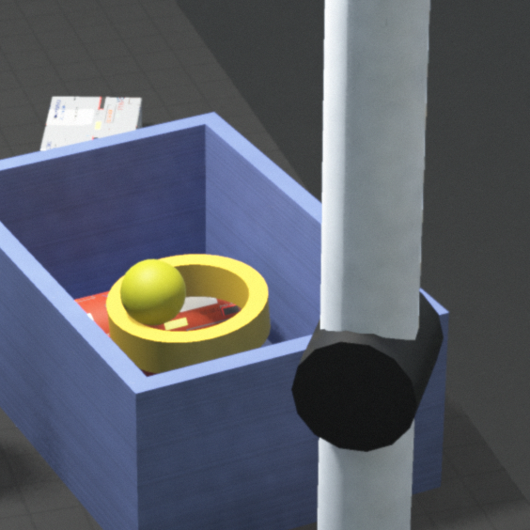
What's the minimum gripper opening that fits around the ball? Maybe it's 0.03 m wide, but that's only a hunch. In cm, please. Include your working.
Depth ≈ 170.8 cm
Opposite edges: (120, 292), (185, 292)
Apparent span = 185 - 120 = 65 px
Focal length ≈ 2860 px
Real span = depth · apparent span / focal length = 170.8 · 65 / 2860 = 3.9 cm
